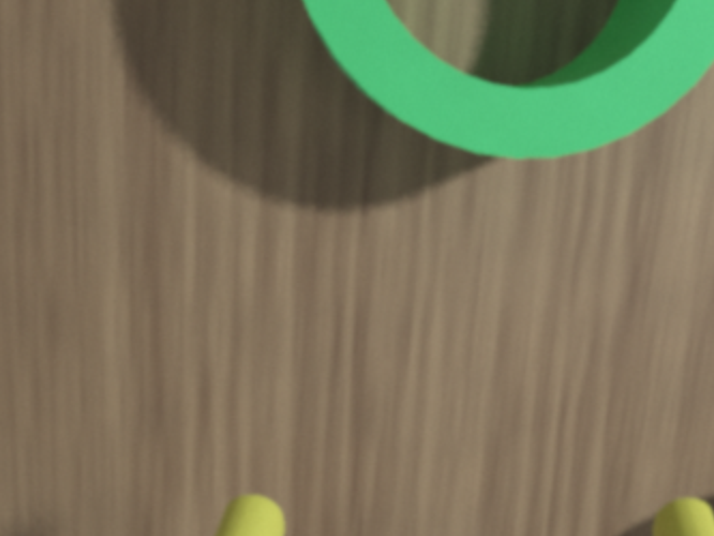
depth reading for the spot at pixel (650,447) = 25.9 centimetres
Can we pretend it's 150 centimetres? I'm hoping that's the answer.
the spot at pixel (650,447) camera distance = 25.9 centimetres
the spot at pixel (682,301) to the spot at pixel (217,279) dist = 13.9 centimetres
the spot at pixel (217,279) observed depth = 24.5 centimetres
